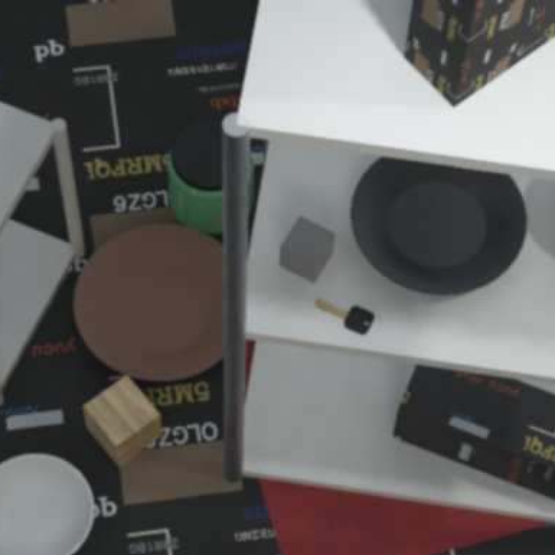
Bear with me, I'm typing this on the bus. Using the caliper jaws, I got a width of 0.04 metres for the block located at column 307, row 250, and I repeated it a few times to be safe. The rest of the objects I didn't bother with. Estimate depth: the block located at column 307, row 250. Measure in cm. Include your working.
Physical span ≈ 4.0 cm (as stated)
Edges: (286, 238), (327, 260)
Span in pixels = sqrt((327 - 286)^2 + (260 - 238)^2) = 47 px
Focal length ≈ 1790 px
Depth = focal length * physical span / span in pixels = 1790 * 4.0 / 47 = 152.3 cm
